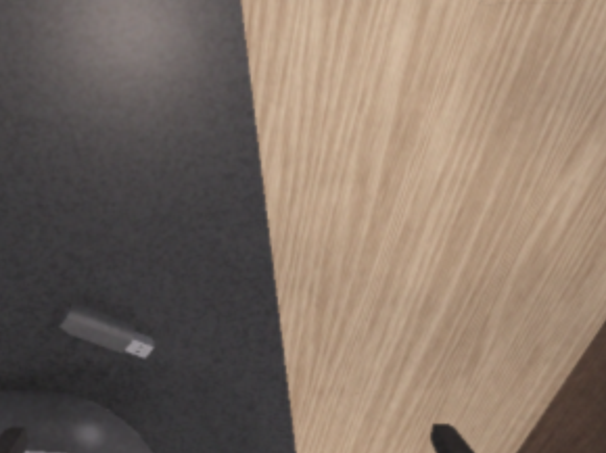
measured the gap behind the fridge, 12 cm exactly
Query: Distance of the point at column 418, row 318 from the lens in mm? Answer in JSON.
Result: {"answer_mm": 282}
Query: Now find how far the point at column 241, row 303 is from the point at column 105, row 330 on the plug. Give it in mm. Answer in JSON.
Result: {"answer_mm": 66}
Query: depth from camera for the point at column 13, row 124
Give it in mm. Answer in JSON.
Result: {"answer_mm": 159}
